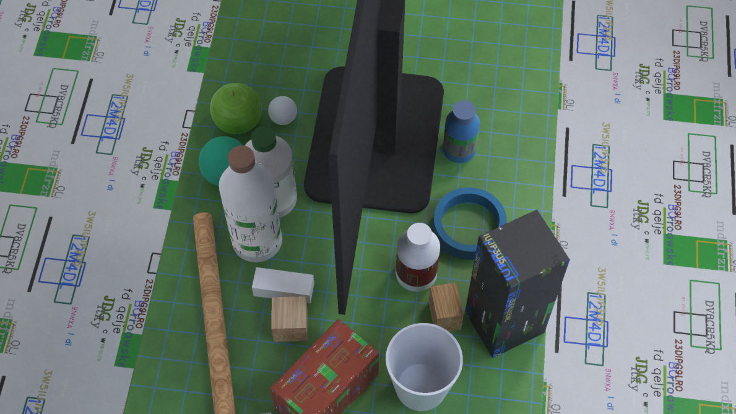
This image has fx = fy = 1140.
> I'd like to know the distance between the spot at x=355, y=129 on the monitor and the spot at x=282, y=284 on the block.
0.312 m.
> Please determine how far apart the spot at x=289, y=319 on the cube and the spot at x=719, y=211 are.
1.409 m.
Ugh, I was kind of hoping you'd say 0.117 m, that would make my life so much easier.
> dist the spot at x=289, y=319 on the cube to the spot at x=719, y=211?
1.409 m.
